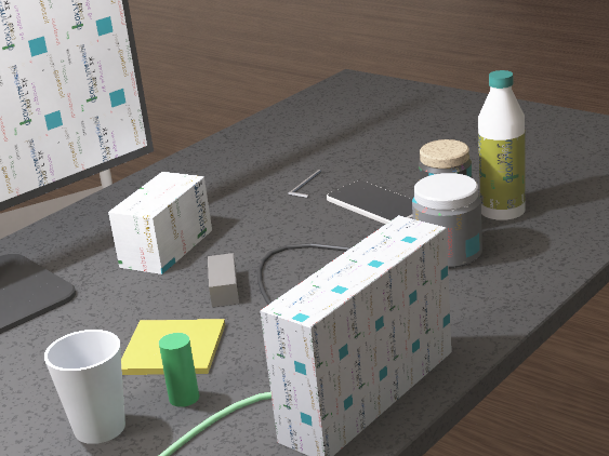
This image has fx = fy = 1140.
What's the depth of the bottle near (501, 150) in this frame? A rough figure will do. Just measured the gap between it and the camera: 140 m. About 143 centimeters, going by the photo. Is 140 m a typo?
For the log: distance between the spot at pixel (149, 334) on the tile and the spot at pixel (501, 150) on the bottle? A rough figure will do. 50 centimeters
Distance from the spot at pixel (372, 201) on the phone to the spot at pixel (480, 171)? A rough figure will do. 16 centimeters
